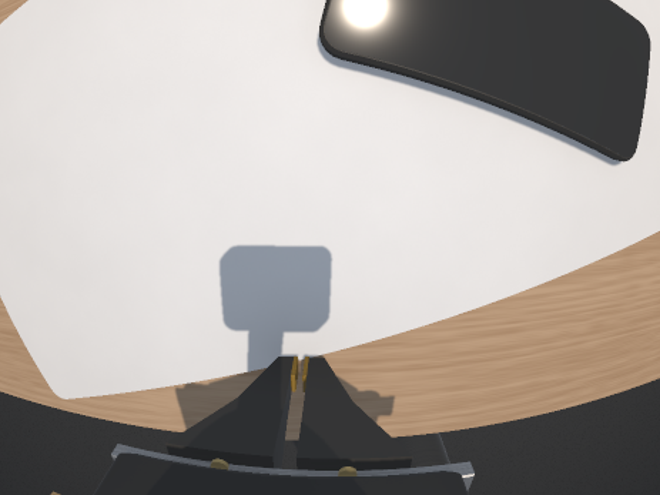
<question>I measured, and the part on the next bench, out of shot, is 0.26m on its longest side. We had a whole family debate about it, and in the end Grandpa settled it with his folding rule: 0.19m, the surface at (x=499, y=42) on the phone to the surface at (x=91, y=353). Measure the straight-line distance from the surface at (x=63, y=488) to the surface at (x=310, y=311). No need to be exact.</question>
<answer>1.56m</answer>
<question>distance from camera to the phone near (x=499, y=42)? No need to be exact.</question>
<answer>0.09m</answer>
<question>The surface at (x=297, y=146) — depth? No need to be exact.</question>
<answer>0.11m</answer>
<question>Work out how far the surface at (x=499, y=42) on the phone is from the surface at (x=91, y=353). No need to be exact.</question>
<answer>0.19m</answer>
